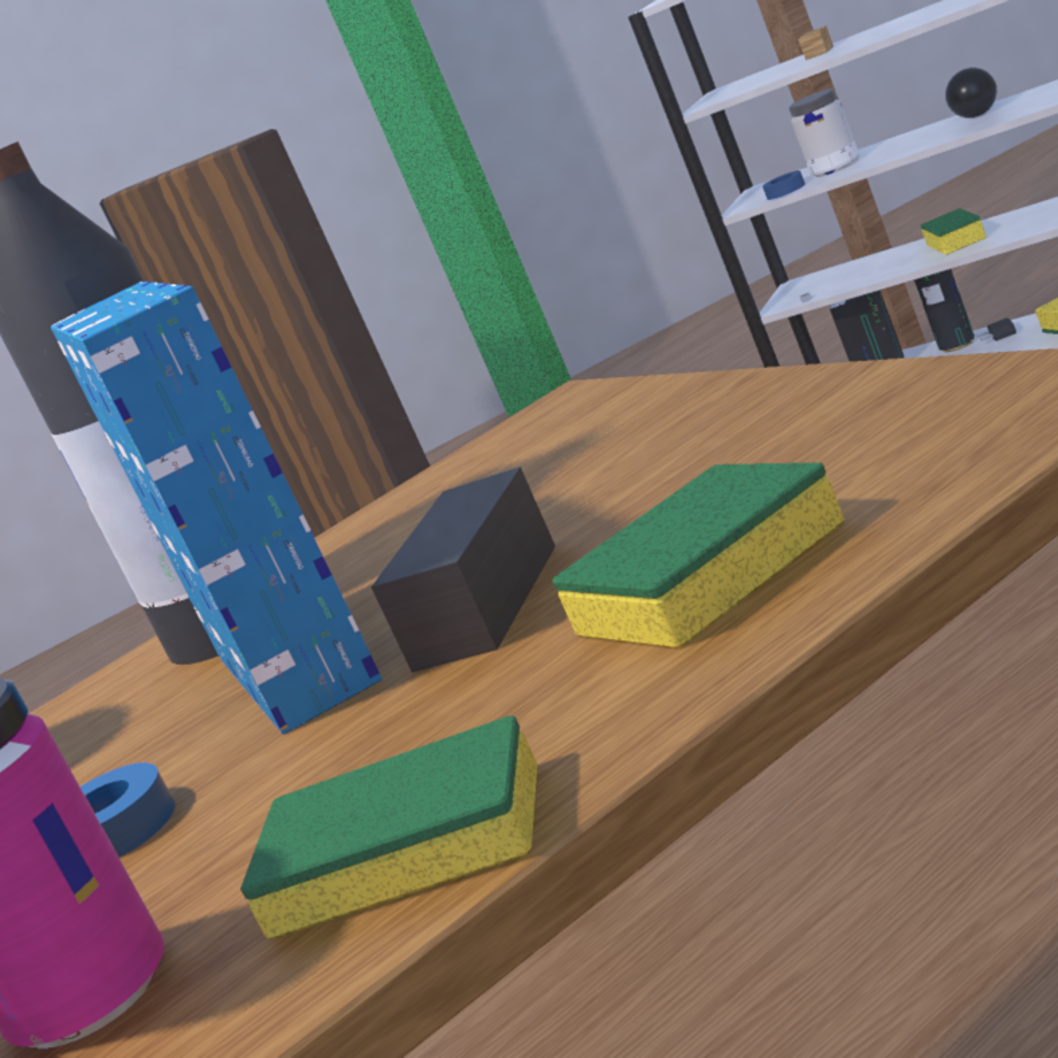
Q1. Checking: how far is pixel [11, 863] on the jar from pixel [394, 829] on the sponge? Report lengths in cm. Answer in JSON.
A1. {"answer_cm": 13.8}

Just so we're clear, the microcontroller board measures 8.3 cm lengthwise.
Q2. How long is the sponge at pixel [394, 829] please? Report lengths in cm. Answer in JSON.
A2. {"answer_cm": 11.6}

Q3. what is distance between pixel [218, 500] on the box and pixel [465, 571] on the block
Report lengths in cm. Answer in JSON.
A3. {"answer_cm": 12.2}

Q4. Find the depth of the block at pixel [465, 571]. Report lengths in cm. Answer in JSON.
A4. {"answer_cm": 79.3}

